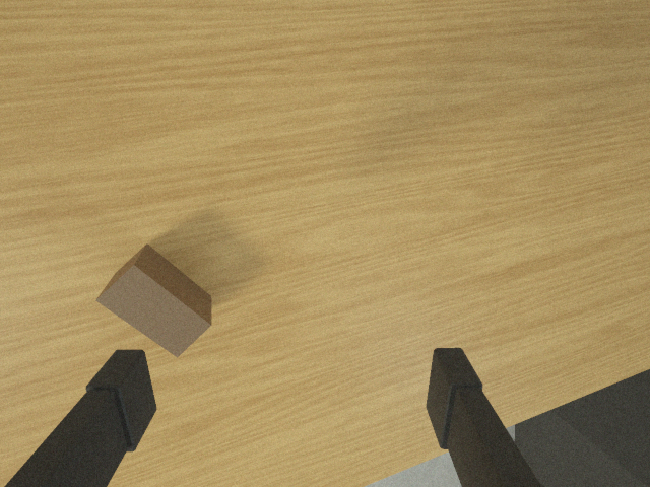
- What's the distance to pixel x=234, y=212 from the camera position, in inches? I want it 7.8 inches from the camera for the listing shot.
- around 9.2 inches
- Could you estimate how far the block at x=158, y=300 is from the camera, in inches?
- around 7.7 inches
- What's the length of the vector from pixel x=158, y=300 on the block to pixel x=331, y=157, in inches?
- around 5.5 inches
